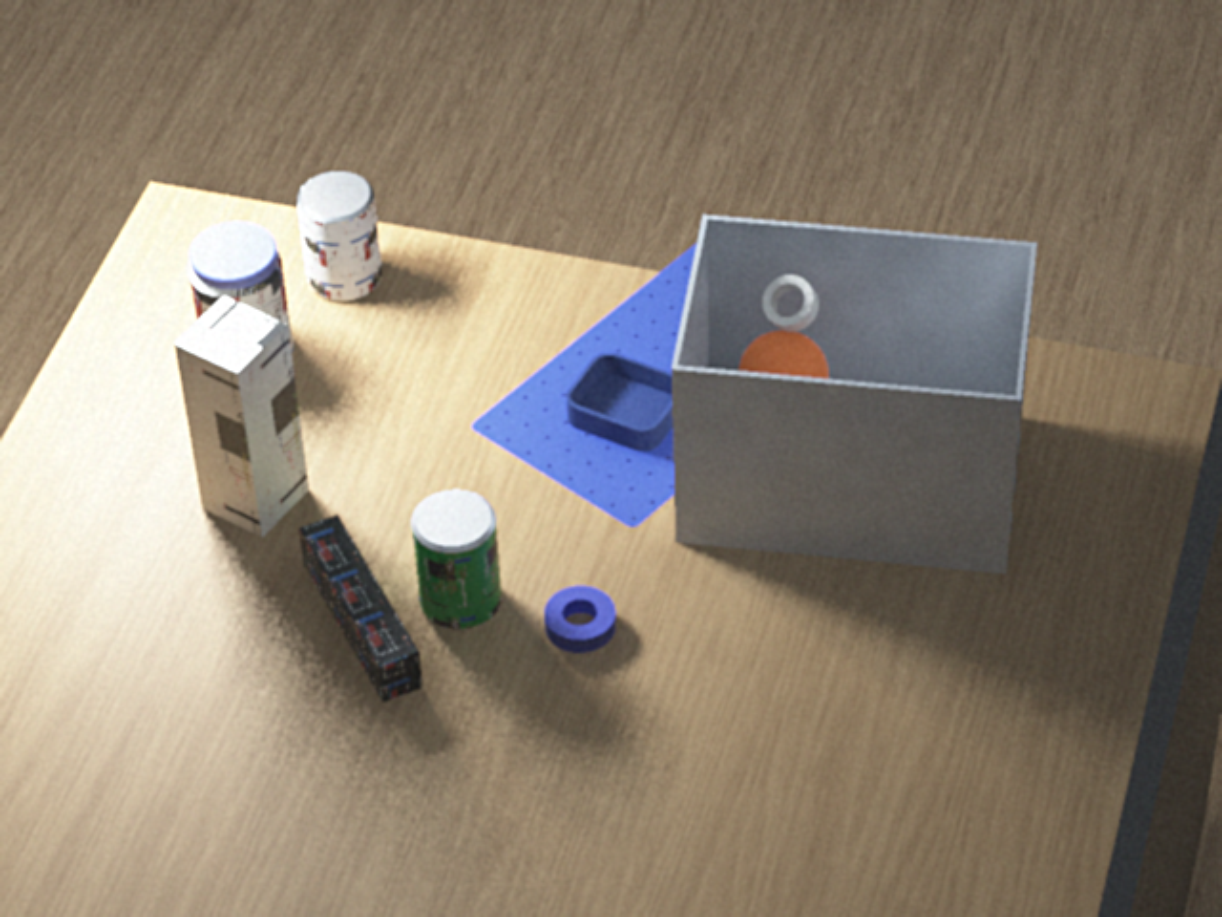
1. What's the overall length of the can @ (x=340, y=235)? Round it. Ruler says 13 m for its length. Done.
That 13 m doesn't fit this picture. I'd estimate 13 cm.
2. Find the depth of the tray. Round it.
314 cm.
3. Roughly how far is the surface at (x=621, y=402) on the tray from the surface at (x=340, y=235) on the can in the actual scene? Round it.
32 cm.
